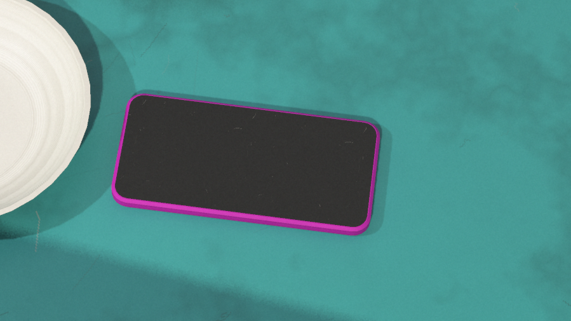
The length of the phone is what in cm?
14.2 cm

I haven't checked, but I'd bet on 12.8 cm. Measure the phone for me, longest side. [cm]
14.2 cm

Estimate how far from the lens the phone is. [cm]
113.7 cm

